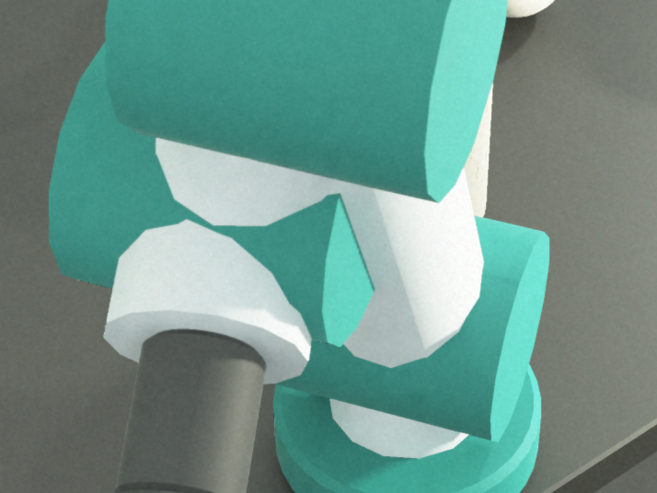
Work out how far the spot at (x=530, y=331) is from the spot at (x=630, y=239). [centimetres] 18.1
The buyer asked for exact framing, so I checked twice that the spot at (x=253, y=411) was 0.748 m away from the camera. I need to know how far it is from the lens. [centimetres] 74.8
